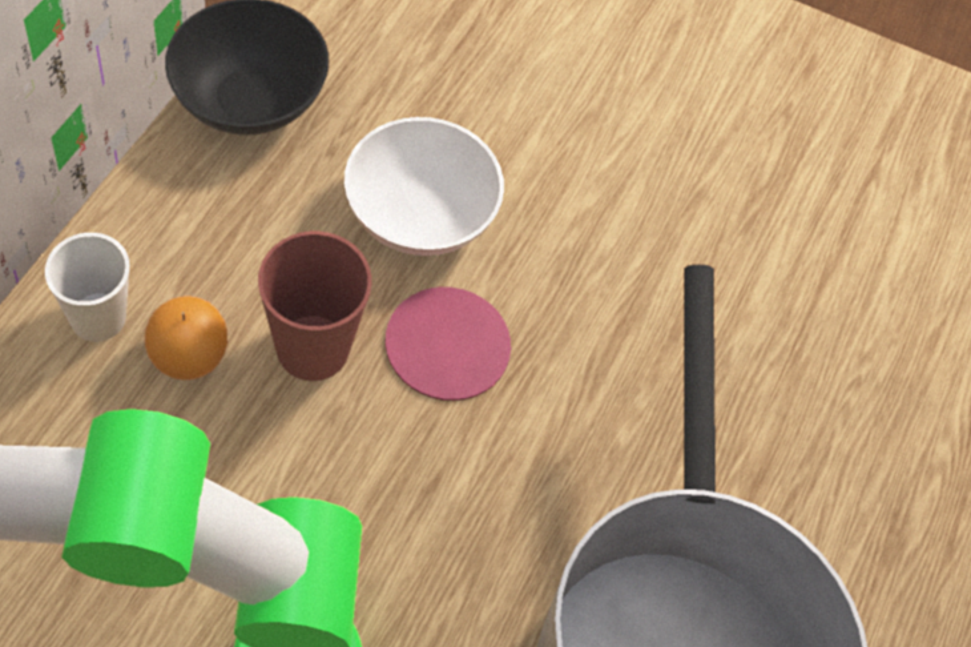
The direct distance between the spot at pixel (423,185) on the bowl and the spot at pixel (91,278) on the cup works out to 30.3 cm.
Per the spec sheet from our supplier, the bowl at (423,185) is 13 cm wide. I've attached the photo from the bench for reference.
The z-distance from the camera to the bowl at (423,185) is 125.4 cm.
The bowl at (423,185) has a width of 13 cm.
